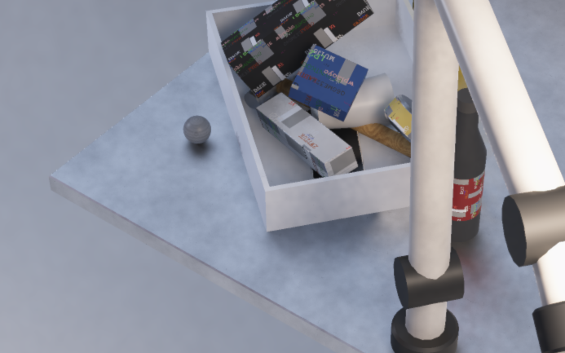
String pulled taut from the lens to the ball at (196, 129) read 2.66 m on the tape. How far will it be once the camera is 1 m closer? It works out to 1.66 m.
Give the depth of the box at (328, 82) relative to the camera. Depth: 2.62 m.
